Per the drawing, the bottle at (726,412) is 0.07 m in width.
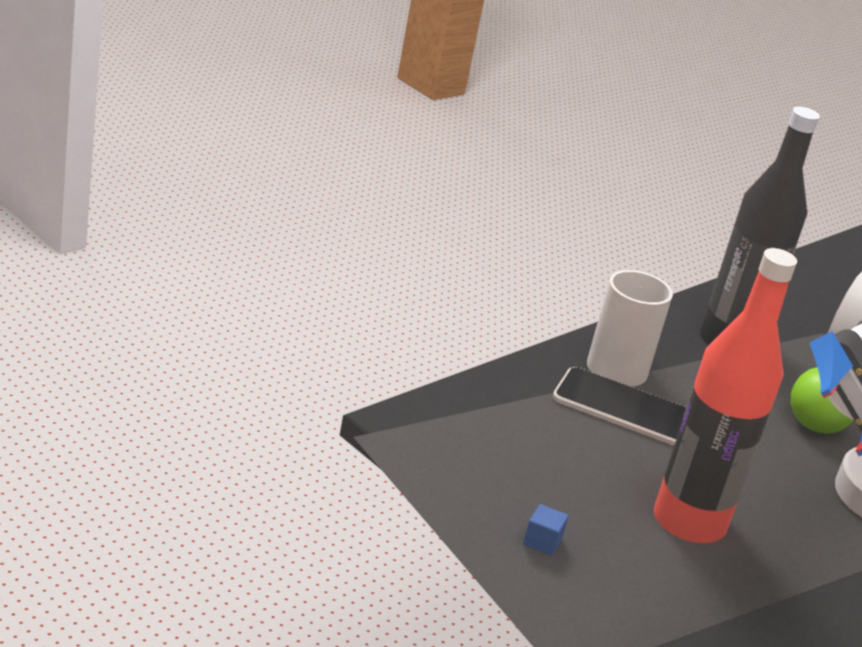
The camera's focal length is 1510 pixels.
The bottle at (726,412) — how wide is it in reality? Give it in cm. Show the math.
Physical size ≈ 7.0 cm (from the question)
No estimate is needed, so the answer is 7.0 cm.
